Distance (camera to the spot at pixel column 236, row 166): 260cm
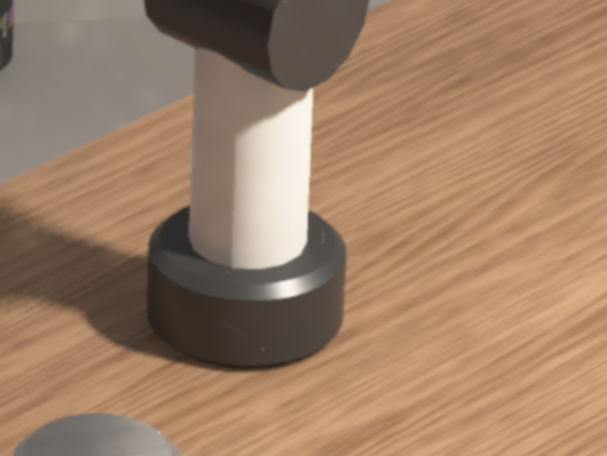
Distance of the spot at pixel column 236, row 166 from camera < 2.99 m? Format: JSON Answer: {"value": true}
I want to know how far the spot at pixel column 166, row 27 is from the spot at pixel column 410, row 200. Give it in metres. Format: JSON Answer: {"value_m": 0.23}
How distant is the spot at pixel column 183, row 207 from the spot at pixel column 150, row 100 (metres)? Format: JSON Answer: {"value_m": 1.59}
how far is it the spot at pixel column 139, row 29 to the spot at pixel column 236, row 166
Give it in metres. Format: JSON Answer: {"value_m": 1.76}
